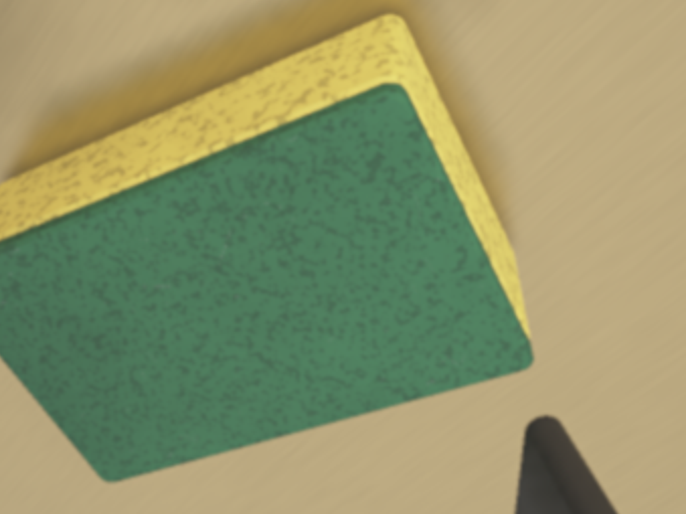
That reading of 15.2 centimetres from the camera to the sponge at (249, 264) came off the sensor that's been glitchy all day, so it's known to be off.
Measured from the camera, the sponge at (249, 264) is 19.5 centimetres away.
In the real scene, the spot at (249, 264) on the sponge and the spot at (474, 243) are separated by 4.6 centimetres, point to point.
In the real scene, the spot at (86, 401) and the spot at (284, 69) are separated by 9.3 centimetres, point to point.
